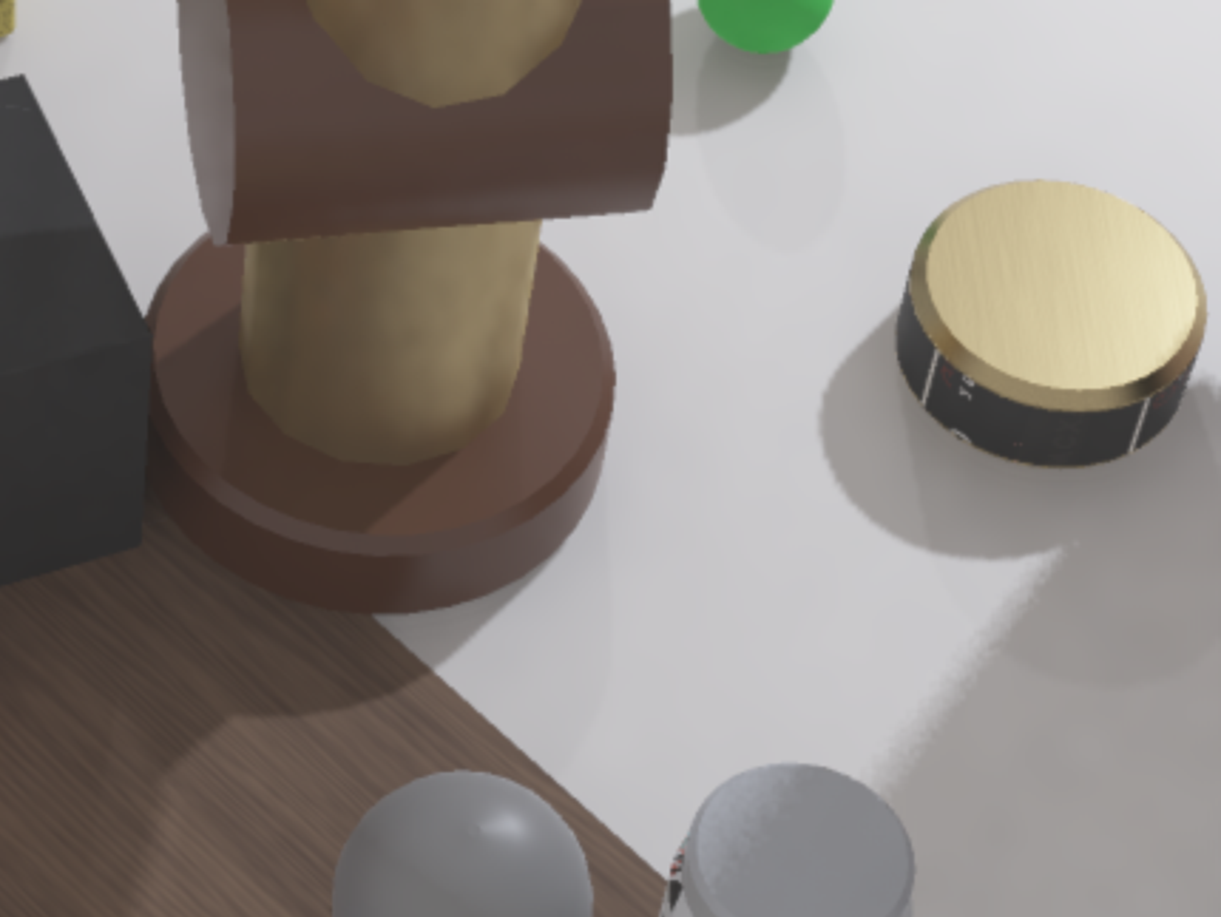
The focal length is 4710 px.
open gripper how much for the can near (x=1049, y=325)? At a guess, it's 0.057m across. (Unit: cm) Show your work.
Depth ≈ 132.8 cm
Edge pixels: (909, 277), (1191, 371)
Span in the image = √((1191 - 909)² + (371 - 277)²) = 297 px
Physical span = depth · span in the image / focal length = 132.8 · 297 / 4710 = 8.4 cm
